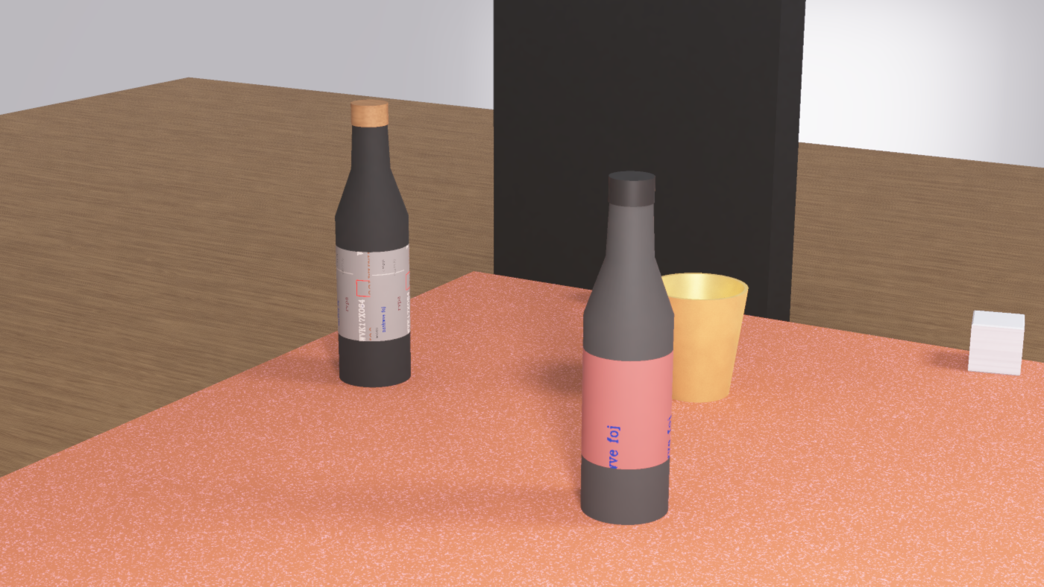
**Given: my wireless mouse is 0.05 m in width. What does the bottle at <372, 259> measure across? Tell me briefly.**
Just about 0.06 m.

